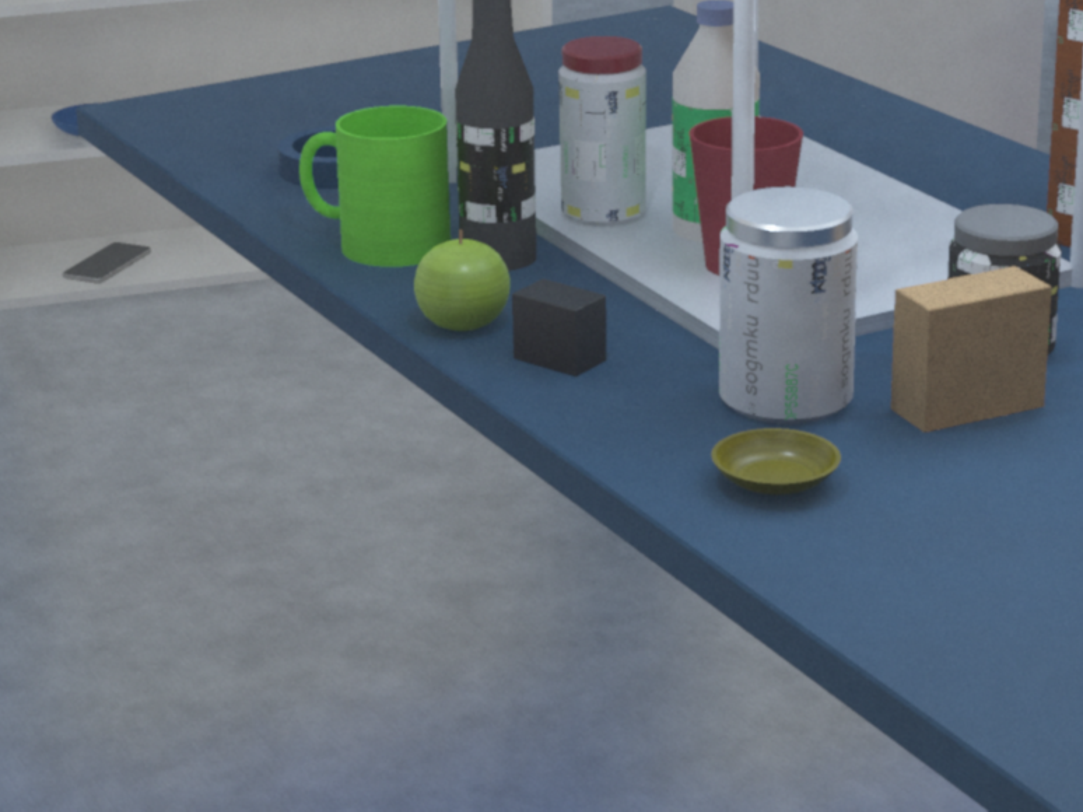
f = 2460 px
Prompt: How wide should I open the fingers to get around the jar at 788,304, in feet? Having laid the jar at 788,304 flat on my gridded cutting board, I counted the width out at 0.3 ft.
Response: 0.3 ft

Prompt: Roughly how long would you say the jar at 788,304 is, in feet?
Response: 0.5 ft

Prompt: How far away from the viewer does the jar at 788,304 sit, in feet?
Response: 5.4 ft

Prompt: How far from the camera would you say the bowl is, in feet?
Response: 5.3 ft

